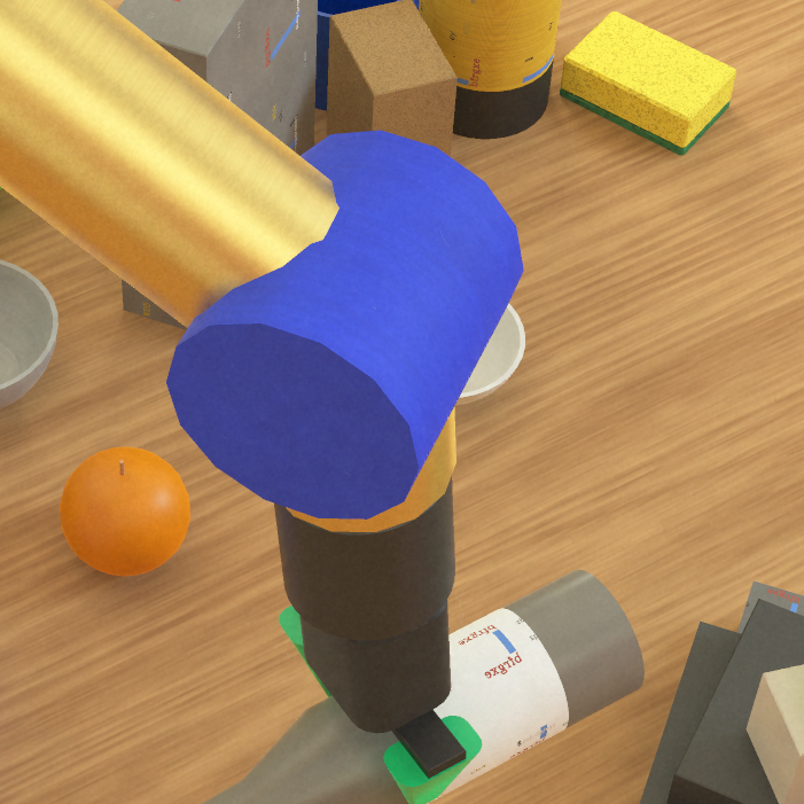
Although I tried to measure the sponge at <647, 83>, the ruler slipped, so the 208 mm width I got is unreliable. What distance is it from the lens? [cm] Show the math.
Real span ≈ 6.8 cm
Opposite edges: (624, 127), (669, 37)
Span in the image = sqrt((669 - 624)^2 + (127 - 37)^2) = 101 px
Focal length ≈ 2350 px
Depth = focal length * real span / span in the image = 2350 * 6.8 / 101 = 158.2 cm
